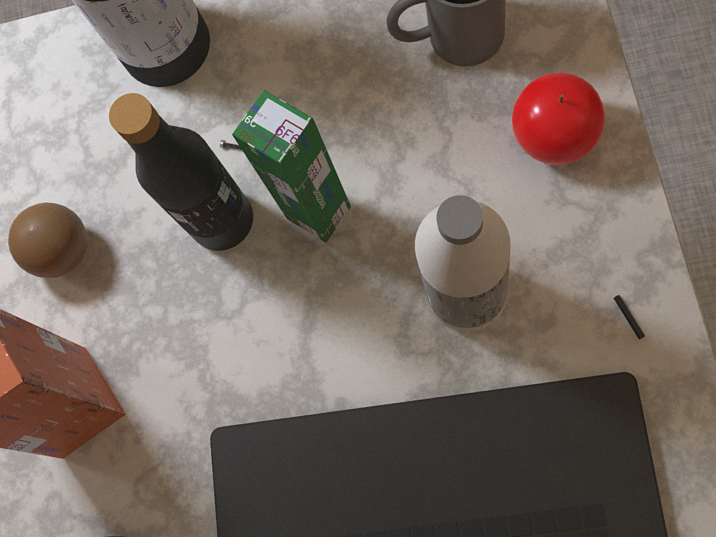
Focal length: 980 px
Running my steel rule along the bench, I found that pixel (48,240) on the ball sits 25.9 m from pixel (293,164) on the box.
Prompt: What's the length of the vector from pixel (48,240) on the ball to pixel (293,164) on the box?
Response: About 25.9 cm, going by the photo. Is 25.9 m a typo?

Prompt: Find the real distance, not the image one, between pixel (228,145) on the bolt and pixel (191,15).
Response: roughly 11.9 cm

